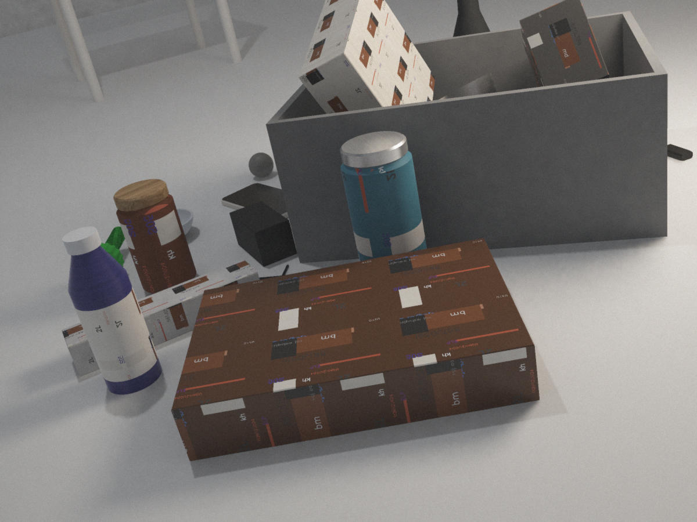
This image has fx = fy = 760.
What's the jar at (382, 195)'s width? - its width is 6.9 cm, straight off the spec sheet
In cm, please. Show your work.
Physical span ≈ 6.9 cm (given)
No estimate is needed, so the answer is 6.9 cm.
